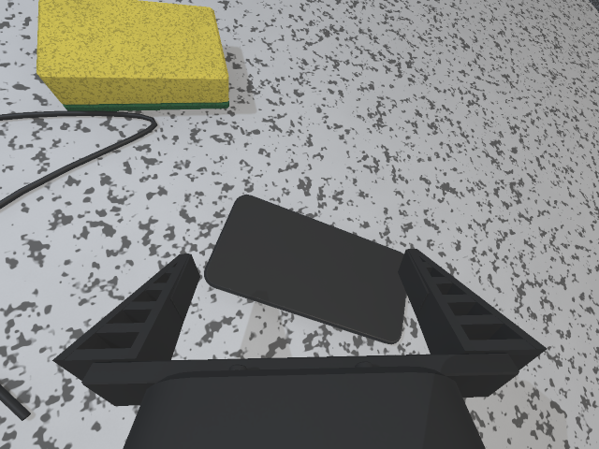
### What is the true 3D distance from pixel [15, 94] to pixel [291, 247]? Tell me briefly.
As the crow flies, pixel [15, 94] to pixel [291, 247] is 0.216 meters.

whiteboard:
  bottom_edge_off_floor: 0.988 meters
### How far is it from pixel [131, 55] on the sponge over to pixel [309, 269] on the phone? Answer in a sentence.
The vector from pixel [131, 55] on the sponge to pixel [309, 269] on the phone has a length of 0.186 meters.

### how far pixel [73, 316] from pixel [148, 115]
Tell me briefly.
From pixel [73, 316] to pixel [148, 115] it is 0.143 meters.

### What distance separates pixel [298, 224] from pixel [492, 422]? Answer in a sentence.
The vector from pixel [298, 224] to pixel [492, 422] has a length of 0.197 meters.

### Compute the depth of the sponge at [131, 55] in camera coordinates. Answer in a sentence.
In camera coordinates, the sponge at [131, 55] has a depth of 0.166 meters.

